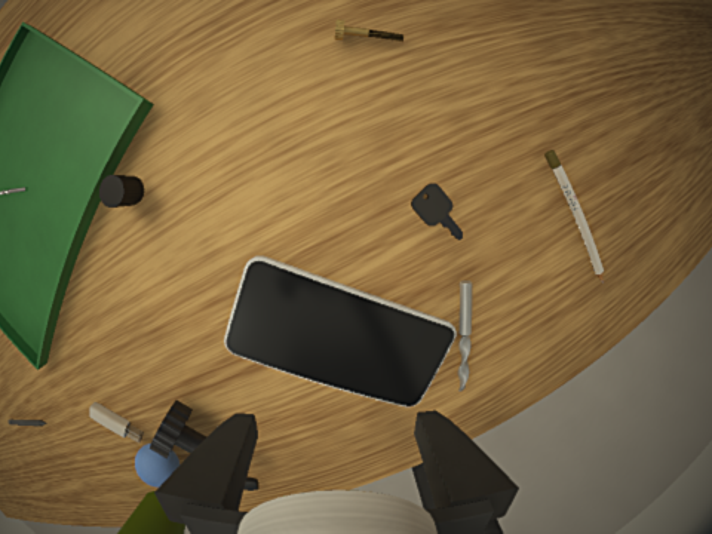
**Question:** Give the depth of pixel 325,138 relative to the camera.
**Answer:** 196 millimeters

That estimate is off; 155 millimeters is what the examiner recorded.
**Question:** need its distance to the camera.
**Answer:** 155 millimeters

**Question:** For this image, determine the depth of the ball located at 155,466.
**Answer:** 160 millimeters

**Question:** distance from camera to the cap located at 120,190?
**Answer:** 130 millimeters

